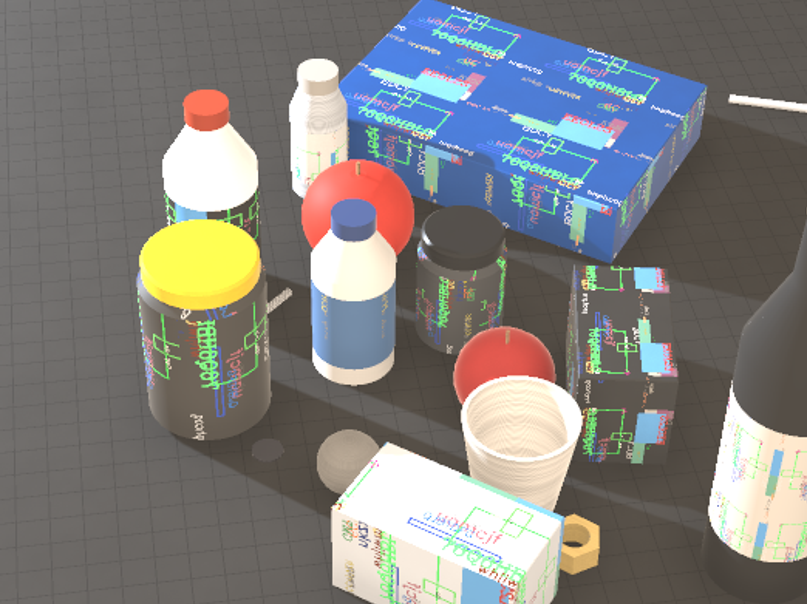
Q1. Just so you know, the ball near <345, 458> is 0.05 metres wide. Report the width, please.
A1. 0.05 metres.

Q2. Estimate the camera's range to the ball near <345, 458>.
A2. 1.54 metres.

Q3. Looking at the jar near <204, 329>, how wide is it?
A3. 0.1 metres.

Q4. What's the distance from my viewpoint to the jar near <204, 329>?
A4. 1.52 metres.

